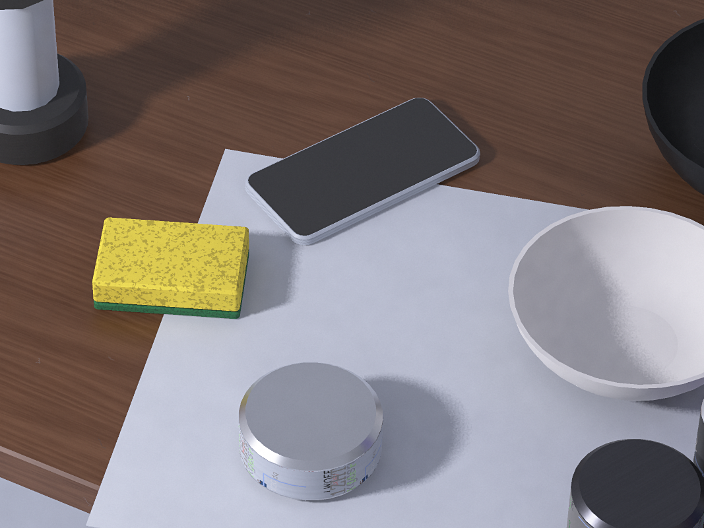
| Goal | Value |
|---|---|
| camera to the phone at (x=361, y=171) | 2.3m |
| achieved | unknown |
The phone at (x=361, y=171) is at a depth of 1.93m.
